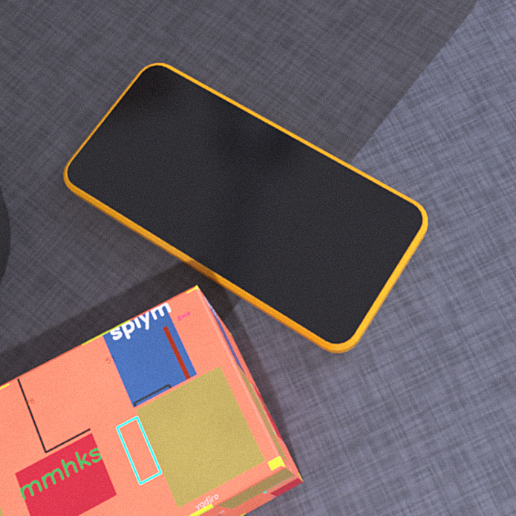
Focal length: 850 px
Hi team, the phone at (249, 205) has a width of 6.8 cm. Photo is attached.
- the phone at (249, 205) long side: 14.1 cm
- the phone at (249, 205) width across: 6.8 cm
